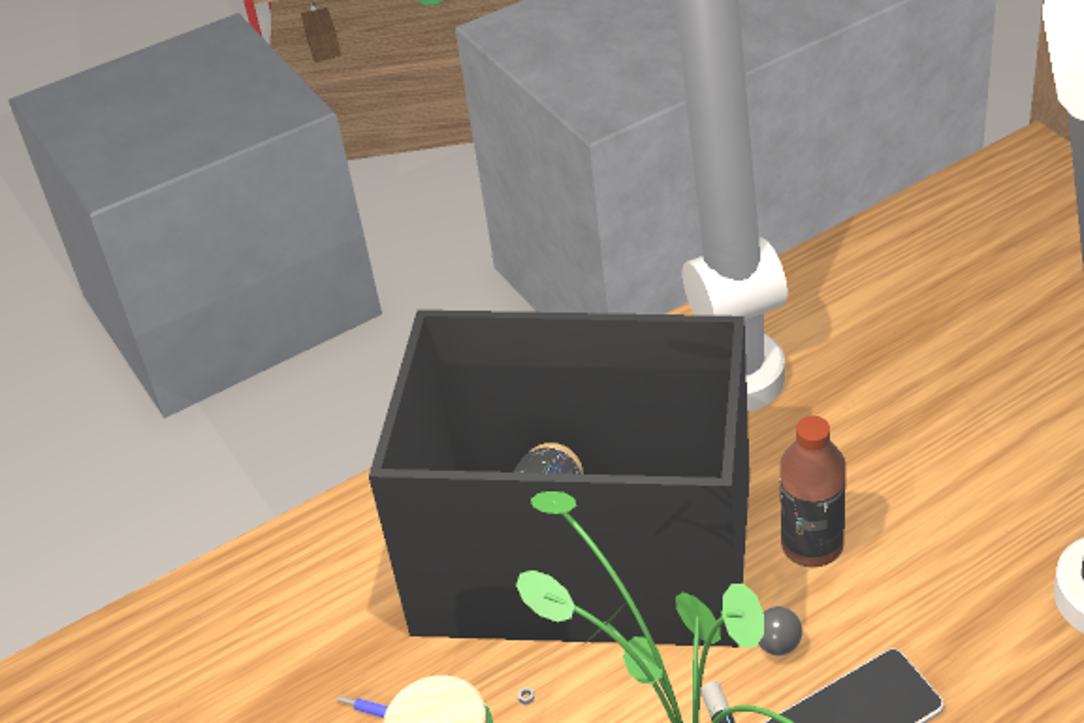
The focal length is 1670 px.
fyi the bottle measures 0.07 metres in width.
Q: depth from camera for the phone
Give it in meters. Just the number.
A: 1.8
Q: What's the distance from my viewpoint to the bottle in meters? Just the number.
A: 1.87
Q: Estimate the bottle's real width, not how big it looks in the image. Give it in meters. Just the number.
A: 0.07
